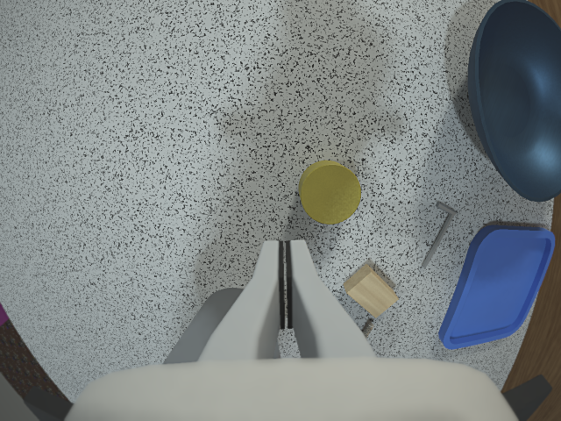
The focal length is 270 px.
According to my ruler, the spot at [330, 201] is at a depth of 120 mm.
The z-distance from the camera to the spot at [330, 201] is 120 mm.
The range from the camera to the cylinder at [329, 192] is 119 mm.
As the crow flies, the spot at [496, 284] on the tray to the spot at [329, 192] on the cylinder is 152 mm.
